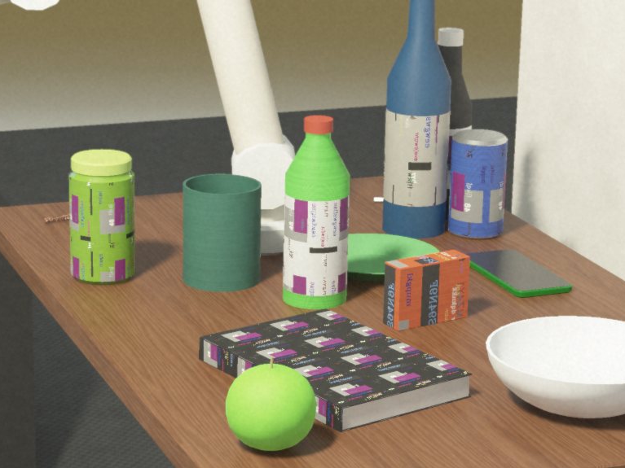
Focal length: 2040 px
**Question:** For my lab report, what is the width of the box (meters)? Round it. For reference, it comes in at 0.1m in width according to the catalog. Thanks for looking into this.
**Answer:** 0.1

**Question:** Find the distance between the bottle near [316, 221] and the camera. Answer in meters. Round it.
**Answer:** 2.3

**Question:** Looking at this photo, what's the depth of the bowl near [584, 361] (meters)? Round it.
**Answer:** 2.1

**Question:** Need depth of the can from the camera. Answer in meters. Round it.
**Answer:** 2.5

